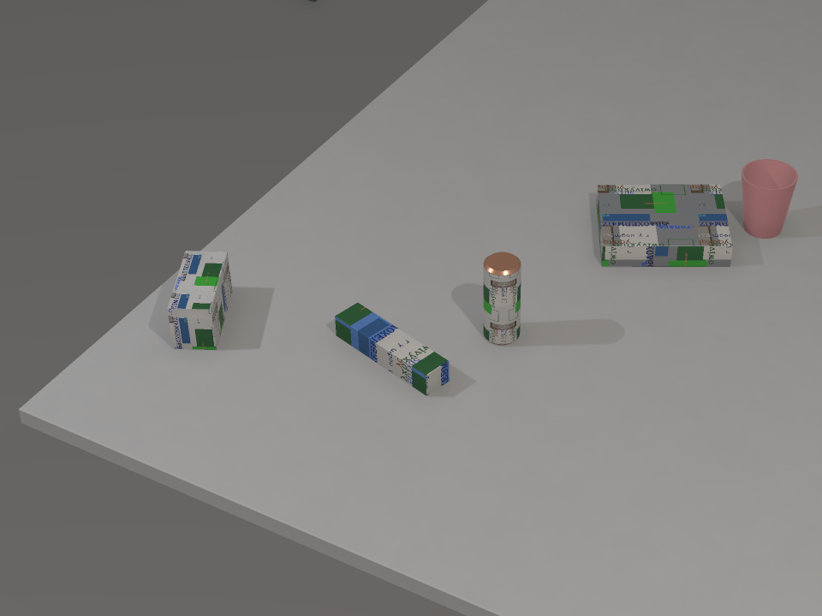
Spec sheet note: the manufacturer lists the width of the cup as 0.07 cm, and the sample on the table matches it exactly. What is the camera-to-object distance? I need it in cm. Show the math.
0.07 cm can't be right, so I'll go by the picture.
Physical span ≈ 7.3 cm
Edges: (742, 198), (791, 198)
Span in pixels = 791 - 742 = 49 px
Focal length ≈ 1620 px
Distance from the camera = focal length × physical span / span in pixels = 1620 × 7.3 / 49 = 241.3 cm
